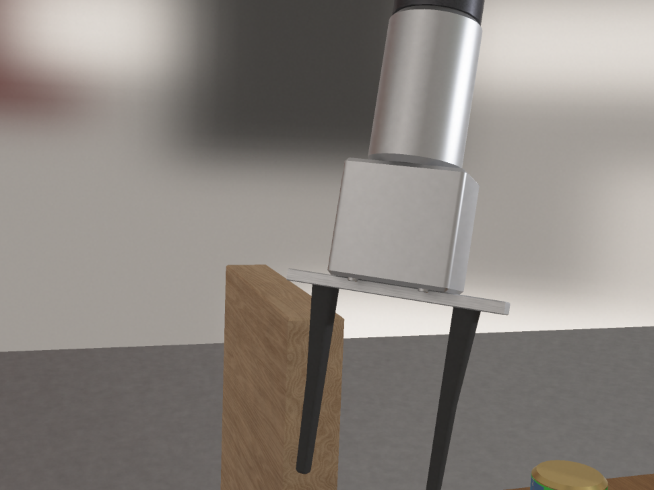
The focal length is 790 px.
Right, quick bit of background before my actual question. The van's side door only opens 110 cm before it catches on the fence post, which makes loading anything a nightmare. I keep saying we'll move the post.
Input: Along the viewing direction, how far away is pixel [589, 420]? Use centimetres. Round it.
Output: 384 cm.
